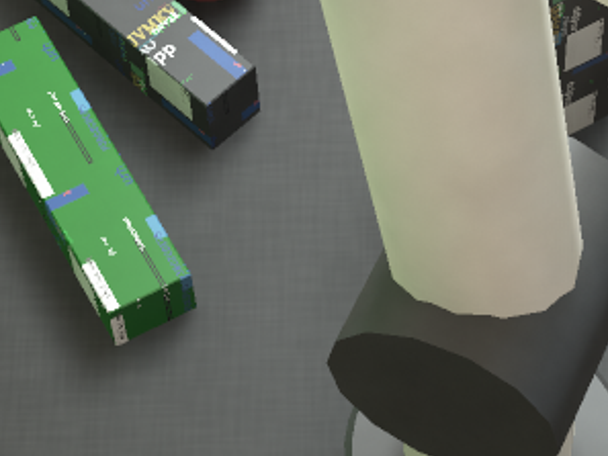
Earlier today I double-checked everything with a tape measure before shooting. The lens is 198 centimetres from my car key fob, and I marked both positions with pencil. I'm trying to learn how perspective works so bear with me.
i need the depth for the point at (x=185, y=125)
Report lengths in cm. Approx. 134 centimetres
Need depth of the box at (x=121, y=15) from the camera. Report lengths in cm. Approx. 133 centimetres
